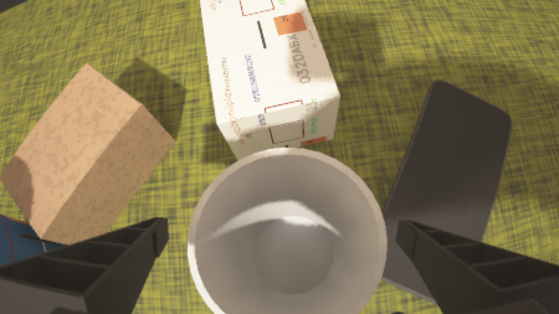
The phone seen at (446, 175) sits 8 inches from the camera.
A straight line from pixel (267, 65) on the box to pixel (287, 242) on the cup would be 4 inches long.
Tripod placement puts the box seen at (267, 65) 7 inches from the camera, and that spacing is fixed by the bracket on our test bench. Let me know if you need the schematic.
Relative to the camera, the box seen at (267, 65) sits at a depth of 7 inches.
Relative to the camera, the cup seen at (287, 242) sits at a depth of 8 inches.
